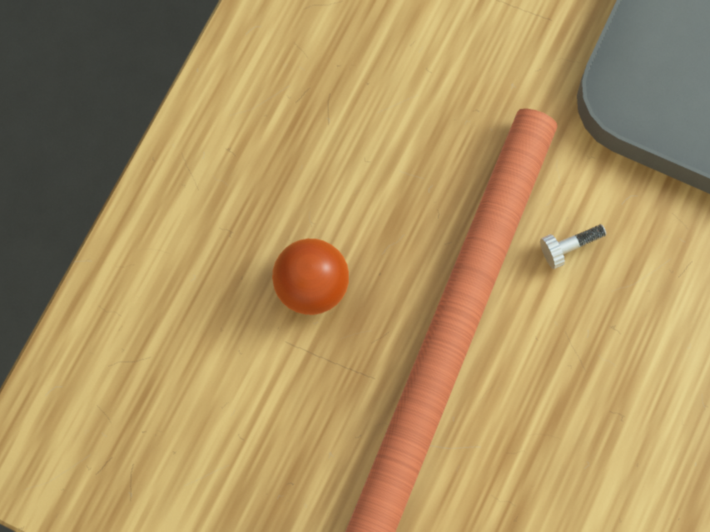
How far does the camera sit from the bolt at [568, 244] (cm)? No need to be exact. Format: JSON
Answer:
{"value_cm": 84}
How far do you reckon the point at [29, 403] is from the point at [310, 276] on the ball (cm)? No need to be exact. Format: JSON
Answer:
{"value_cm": 17}
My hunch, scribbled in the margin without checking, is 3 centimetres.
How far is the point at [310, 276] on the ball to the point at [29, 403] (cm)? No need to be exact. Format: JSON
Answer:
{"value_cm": 17}
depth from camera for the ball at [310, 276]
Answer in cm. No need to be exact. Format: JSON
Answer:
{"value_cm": 80}
